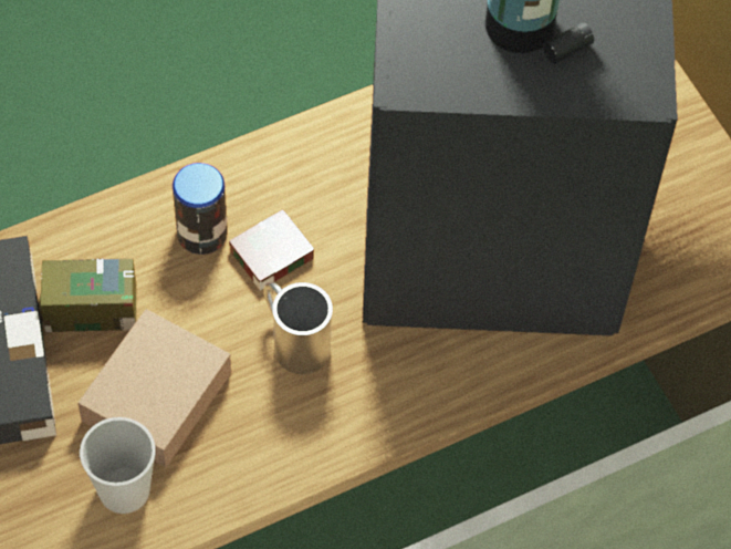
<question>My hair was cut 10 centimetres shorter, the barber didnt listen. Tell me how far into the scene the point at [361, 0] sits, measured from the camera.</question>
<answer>It's about 378 centimetres away.</answer>
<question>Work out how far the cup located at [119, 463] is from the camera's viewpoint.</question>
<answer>Close to 253 centimetres.</answer>
